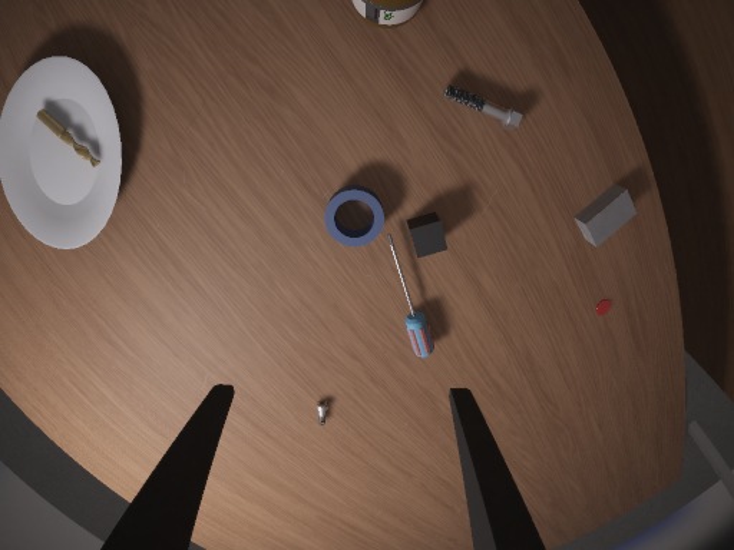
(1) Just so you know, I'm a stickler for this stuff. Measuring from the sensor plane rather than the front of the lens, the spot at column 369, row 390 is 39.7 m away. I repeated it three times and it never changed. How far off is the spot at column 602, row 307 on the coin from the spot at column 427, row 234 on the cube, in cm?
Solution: Roughly 22.7 cm.
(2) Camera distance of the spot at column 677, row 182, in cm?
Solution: Roughly 53.1 cm.
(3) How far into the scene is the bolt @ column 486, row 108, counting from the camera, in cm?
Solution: Roughly 25.7 cm.
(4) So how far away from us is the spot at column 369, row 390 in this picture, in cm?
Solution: That 39.7 m doesn't fit this picture. I'd estimate 39.7 cm.
